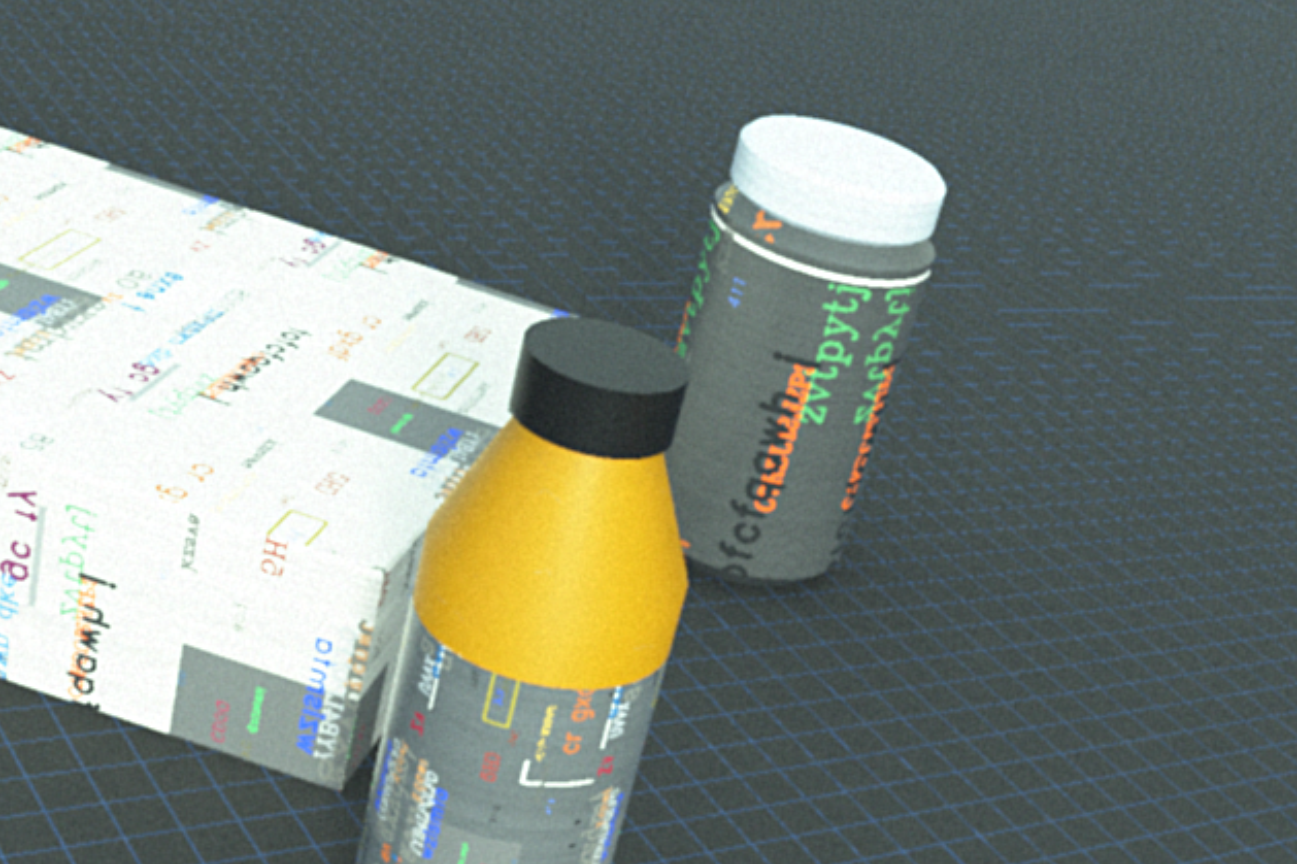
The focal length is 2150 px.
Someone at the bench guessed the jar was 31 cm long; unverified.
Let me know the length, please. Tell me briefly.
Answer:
Around 12.8 cm, longest side.
